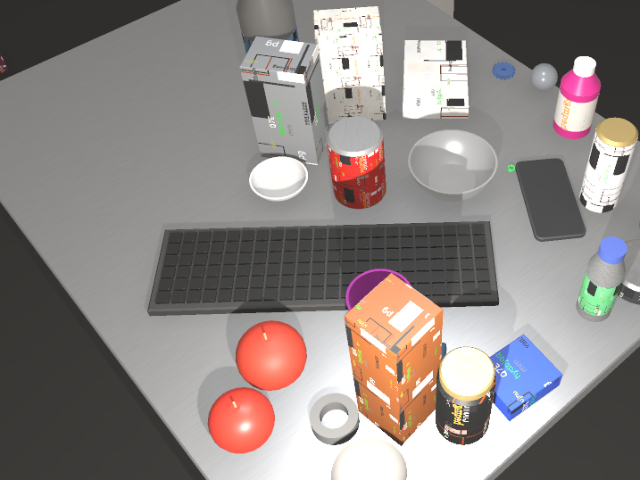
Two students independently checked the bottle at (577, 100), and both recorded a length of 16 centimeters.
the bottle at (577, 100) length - 16 centimeters
